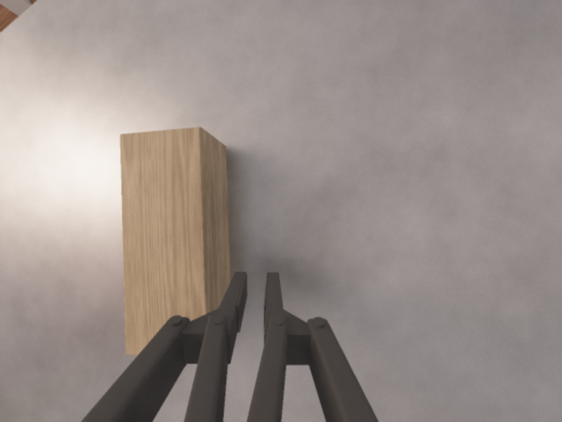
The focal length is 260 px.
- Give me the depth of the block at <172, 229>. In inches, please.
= 5.1
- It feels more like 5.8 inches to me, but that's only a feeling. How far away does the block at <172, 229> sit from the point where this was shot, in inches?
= 5.1
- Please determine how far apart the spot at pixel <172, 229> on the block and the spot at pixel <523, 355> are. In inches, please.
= 8
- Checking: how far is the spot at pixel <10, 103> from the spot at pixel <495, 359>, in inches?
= 14.3
